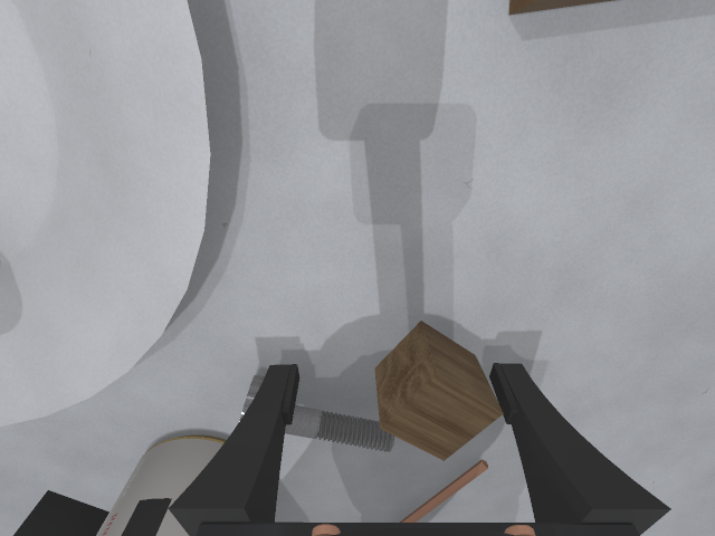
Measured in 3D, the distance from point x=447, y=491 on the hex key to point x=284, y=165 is 157mm.
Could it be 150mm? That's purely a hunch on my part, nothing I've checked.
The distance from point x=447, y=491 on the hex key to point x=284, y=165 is 157mm.
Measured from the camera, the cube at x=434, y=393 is 100mm away.
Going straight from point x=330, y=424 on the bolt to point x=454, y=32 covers 122mm.
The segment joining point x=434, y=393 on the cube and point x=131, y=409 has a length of 117mm.
